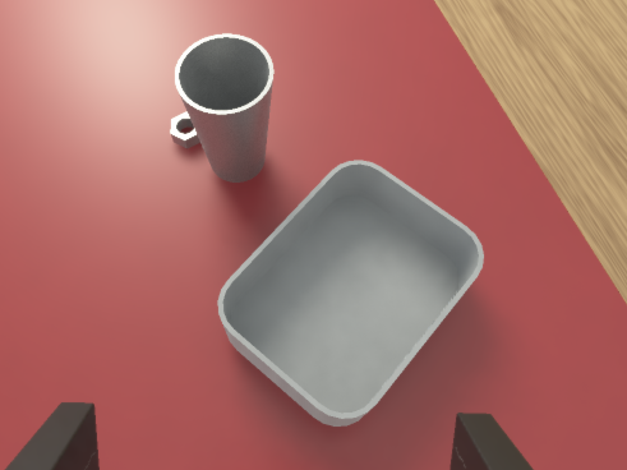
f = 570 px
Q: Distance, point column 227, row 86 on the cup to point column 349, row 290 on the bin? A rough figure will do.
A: That's roughly 0.19 m.
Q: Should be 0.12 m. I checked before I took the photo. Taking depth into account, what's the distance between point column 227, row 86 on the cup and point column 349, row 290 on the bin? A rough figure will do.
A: 0.12 m
